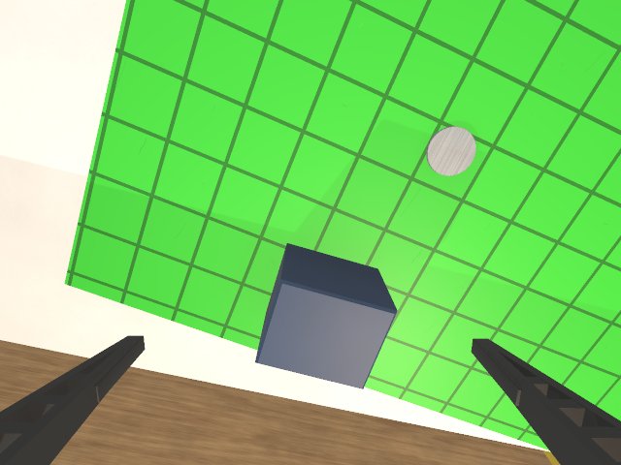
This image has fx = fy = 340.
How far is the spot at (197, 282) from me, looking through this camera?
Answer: 7.6 inches.
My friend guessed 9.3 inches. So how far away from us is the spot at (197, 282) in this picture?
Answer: 7.6 inches.
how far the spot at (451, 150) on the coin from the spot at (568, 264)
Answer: 3.8 inches.
